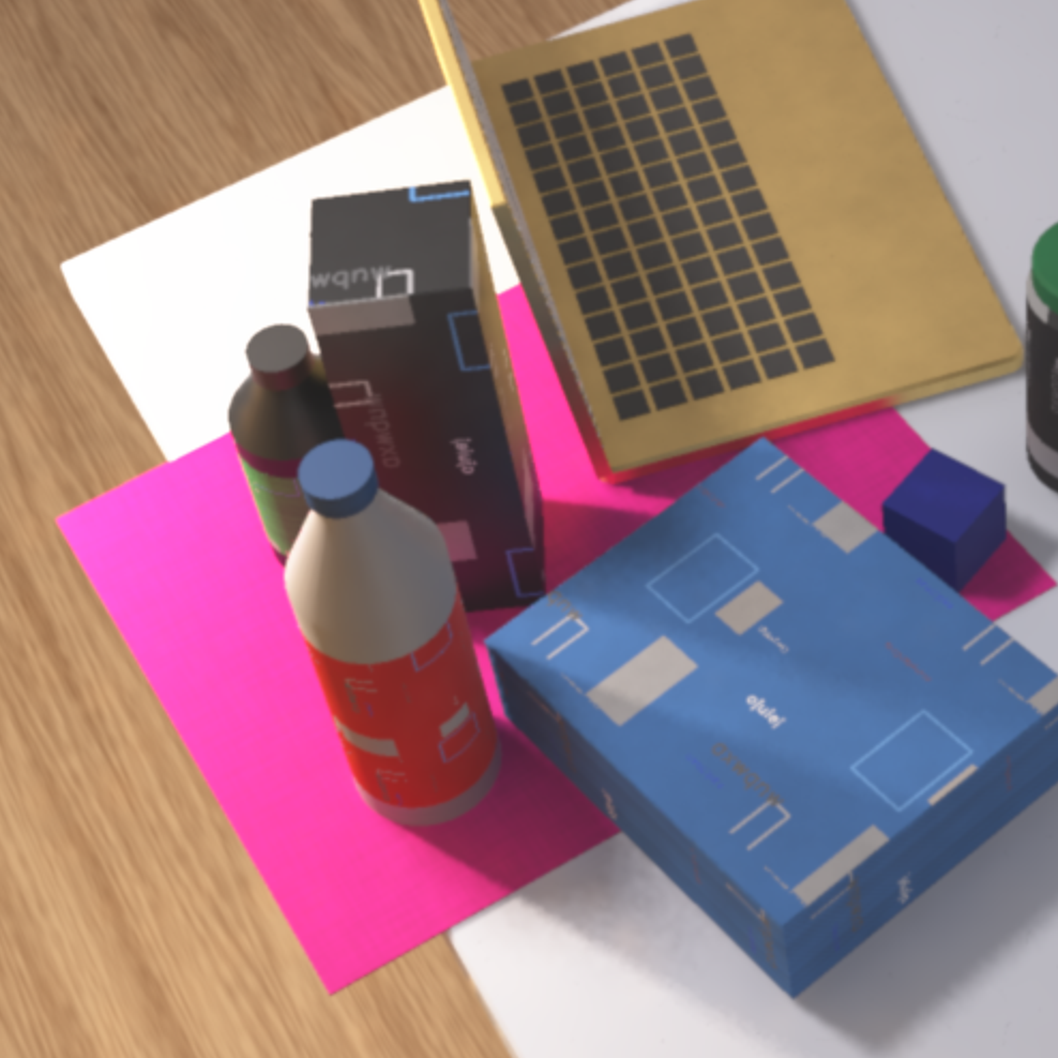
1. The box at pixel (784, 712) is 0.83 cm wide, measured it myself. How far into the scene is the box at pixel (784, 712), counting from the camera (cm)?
111.3 cm
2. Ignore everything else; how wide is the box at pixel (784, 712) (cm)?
Roughly 20.4 cm. The 0.83 cm figure must have the wrong number or unit.
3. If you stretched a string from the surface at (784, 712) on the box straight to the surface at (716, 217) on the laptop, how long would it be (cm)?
35 cm
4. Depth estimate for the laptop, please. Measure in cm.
137.7 cm
